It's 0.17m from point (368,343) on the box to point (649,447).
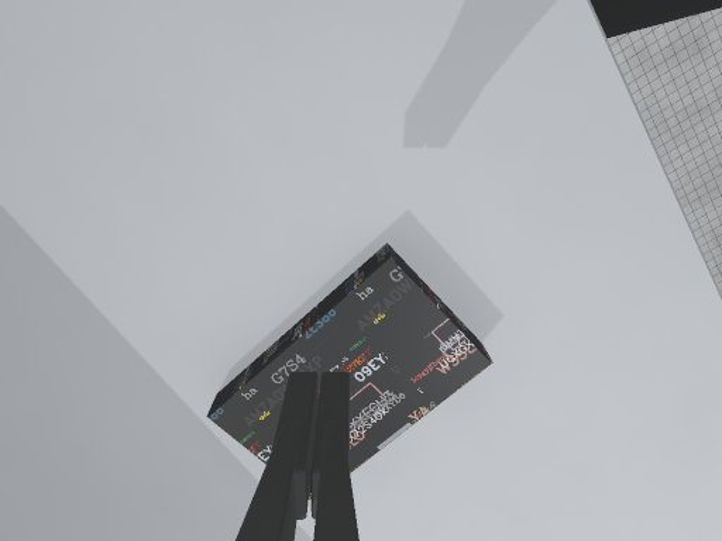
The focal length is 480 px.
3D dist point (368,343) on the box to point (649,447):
0.17m.
